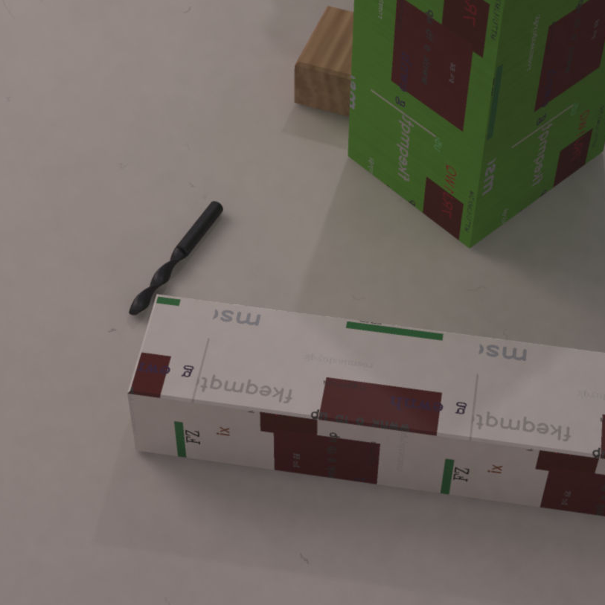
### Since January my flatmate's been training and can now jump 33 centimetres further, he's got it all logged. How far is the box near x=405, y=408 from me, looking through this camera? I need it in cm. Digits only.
46.3

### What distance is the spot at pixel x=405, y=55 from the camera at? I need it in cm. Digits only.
51.7

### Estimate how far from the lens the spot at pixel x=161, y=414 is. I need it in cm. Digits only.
47.4

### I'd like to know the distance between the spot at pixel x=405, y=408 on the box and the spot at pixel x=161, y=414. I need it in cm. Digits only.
7.9

